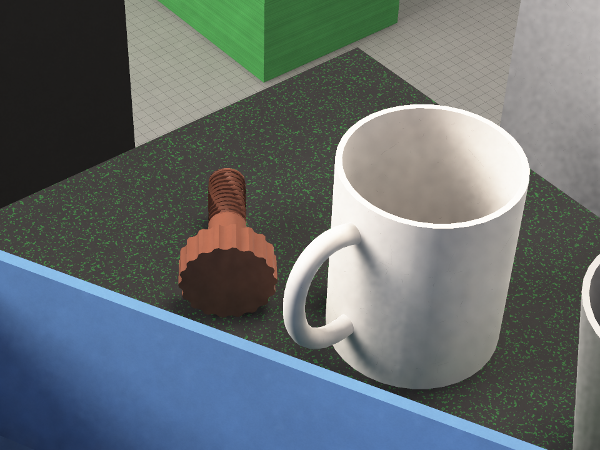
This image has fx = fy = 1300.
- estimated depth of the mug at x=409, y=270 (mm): 565
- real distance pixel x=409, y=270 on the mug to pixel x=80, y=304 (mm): 148
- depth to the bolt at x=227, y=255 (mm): 618
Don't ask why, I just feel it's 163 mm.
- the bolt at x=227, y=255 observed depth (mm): 618
